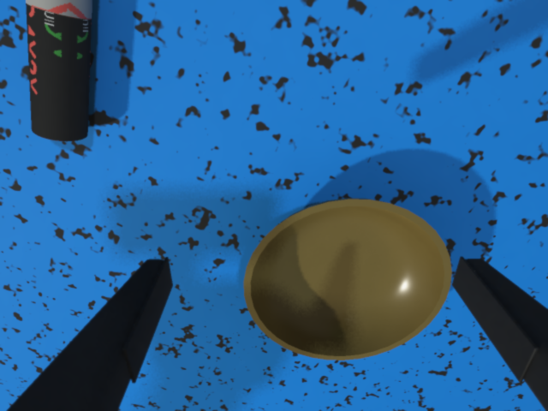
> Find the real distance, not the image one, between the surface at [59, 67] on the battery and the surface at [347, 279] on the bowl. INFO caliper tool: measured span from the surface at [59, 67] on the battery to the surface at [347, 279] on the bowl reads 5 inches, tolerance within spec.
5 inches
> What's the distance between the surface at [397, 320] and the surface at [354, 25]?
5 inches
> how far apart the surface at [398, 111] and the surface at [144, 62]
3 inches
